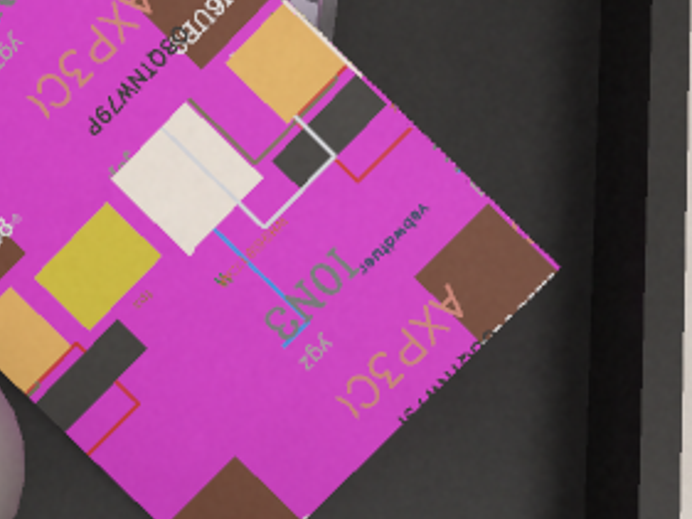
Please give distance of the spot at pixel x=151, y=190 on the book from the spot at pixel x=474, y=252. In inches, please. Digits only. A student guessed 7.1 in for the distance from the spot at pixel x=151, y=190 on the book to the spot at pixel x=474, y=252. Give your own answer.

3.3

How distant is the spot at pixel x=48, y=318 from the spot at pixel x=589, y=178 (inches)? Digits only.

6.3

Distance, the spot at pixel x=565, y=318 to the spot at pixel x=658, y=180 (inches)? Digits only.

2.9

